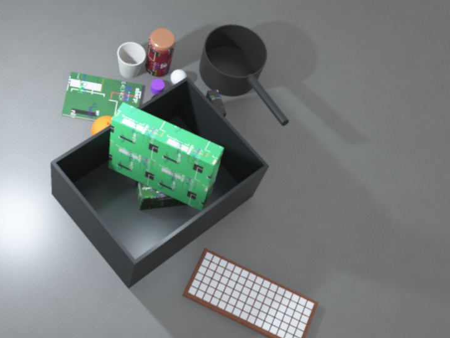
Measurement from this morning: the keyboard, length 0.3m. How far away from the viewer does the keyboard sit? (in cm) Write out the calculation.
Real size = 30.0 cm (as stated)
Endpoints: (193, 272), (308, 327)
Size in pixels = √((308 − 193)² + (327 − 272)²) = 127 px
Focal length ≈ 740 px
Distance = focal length × real size ÷ size in pixels = 740 × 30.0 ÷ 127 = 174.8 cm
